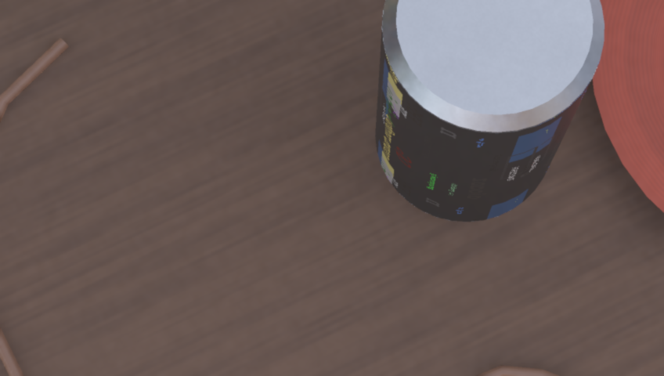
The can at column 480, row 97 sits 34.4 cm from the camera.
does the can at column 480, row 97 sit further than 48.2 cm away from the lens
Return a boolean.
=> false
